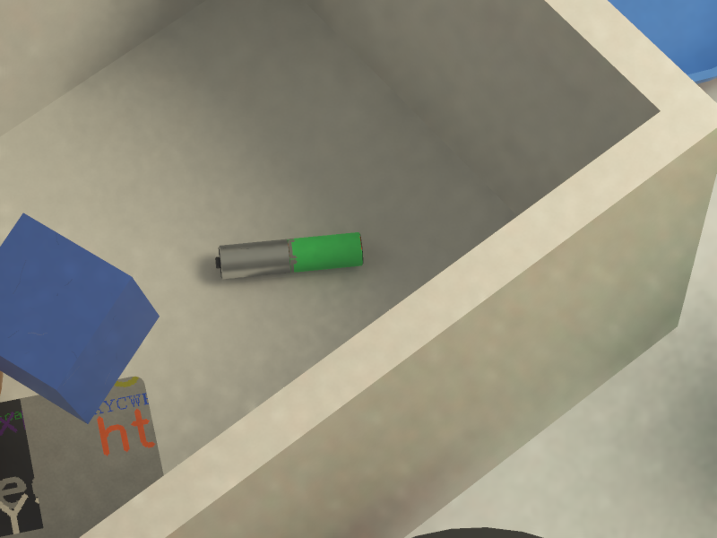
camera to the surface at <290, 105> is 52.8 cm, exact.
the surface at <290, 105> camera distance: 52.8 cm
